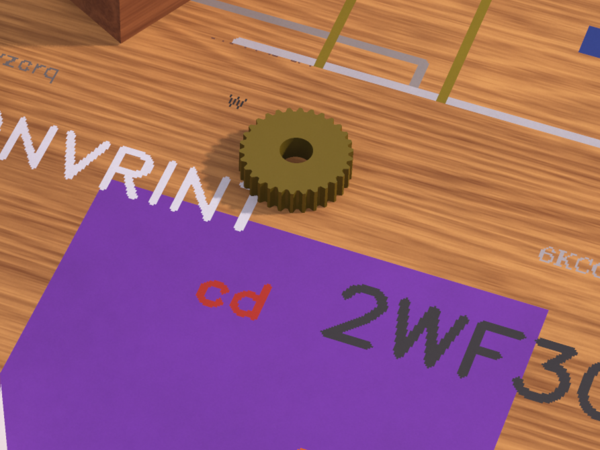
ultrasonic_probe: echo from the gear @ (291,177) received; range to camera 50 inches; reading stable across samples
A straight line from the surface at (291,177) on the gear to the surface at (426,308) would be 3 inches long.
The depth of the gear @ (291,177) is 50 inches.
